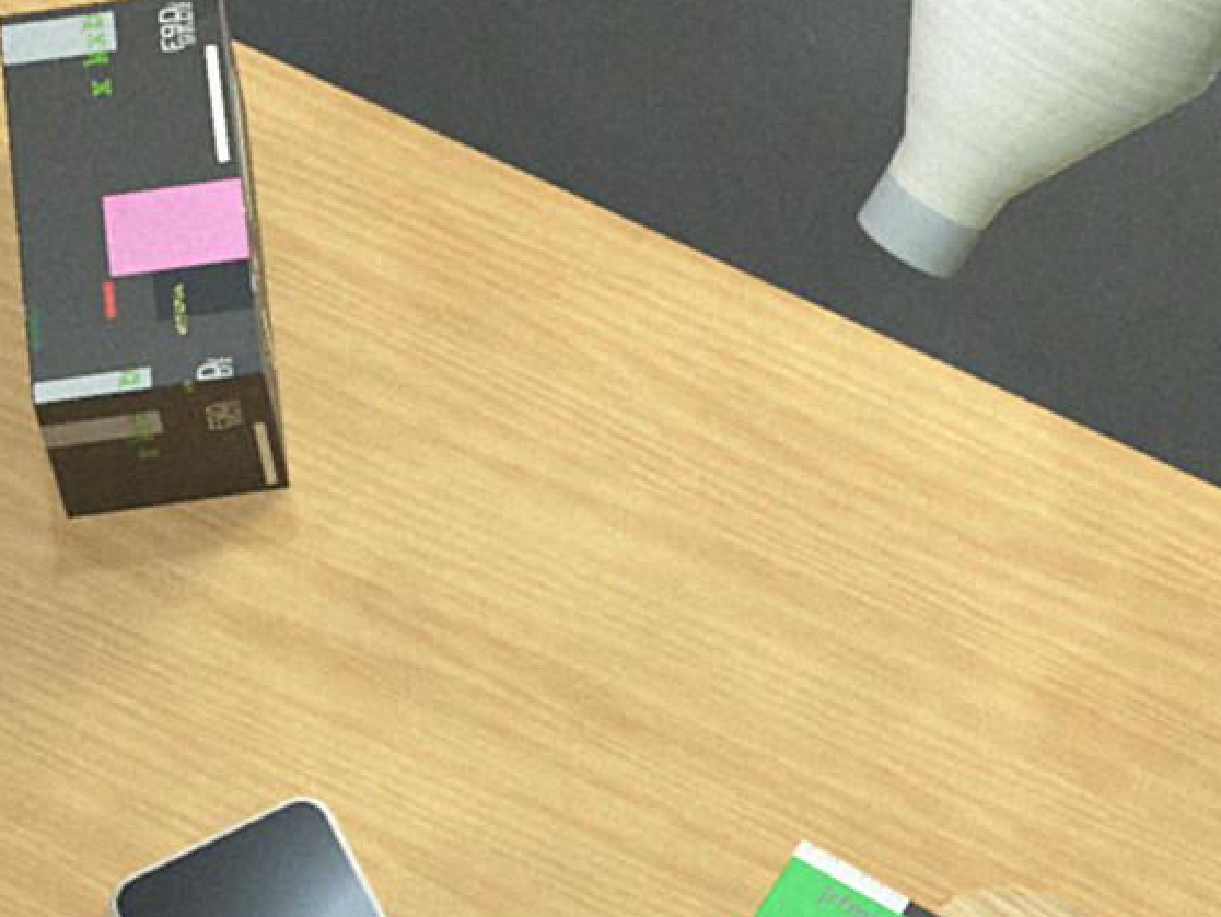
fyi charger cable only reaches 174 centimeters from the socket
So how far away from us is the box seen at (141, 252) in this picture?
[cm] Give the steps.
True span ≈ 15.1 cm
Opposite edges: (109, 0), (168, 505)
Apparent span = √((168 - 109)² + (505 - 0)²) = 508 px
Focal length ≈ 5430 px
Distance = focal length × true span / apparent span = 5430 × 15.1 / 508 = 161.4 cm
